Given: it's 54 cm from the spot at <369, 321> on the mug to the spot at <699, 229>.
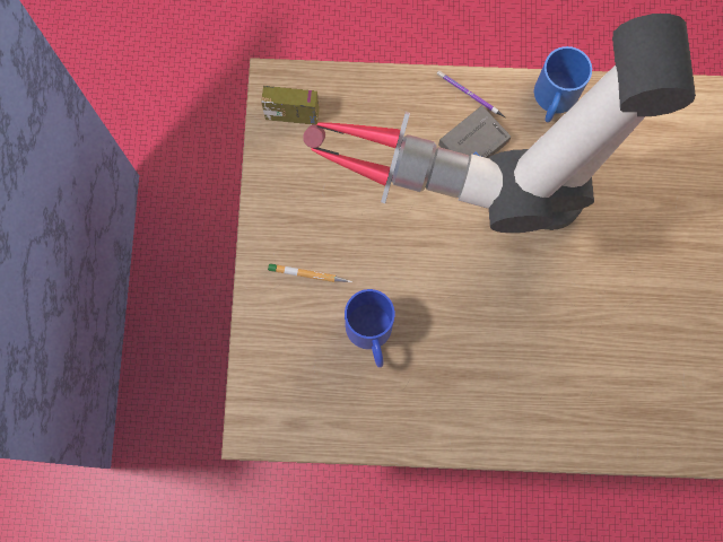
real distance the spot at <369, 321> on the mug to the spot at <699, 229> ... 54 cm
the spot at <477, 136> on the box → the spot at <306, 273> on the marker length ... 35 cm
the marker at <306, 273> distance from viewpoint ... 146 cm
